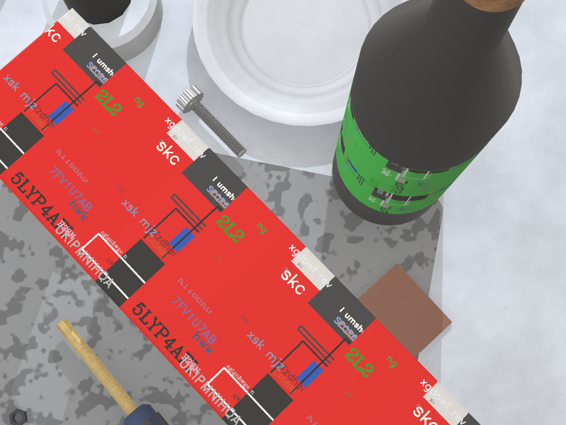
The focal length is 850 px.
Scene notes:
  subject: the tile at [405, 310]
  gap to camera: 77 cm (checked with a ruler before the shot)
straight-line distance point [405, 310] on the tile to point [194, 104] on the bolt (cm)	27.2
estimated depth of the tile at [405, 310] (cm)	77
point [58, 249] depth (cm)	78.3
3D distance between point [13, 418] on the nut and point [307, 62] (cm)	42.4
